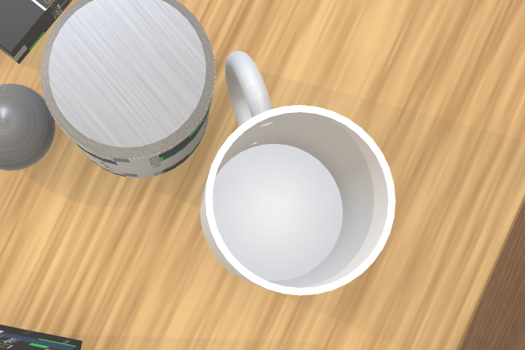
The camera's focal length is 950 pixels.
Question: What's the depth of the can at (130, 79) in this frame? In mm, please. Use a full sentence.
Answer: The scene depth at the can at (130, 79) is 397 millimeters.

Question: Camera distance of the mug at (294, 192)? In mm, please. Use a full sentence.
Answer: The mug at (294, 192) has a depth from the camera of 498 millimeters.

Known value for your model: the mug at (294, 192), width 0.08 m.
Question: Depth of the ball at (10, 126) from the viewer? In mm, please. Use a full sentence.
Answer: The distance between the lens and the ball at (10, 126) is 487 millimeters.

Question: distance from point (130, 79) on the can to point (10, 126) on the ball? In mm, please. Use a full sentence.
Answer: From point (130, 79) on the can to point (10, 126) on the ball it is 96 millimeters.

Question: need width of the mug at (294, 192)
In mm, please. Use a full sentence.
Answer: The true width of the mug at (294, 192) is 80 millimeters.

